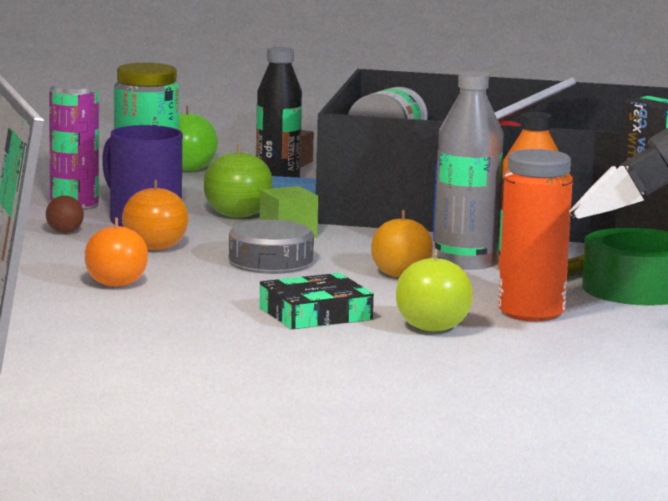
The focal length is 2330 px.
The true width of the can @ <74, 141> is 0.05 m.
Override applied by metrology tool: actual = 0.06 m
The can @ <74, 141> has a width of 0.06 m.
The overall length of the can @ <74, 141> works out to 0.14 m.
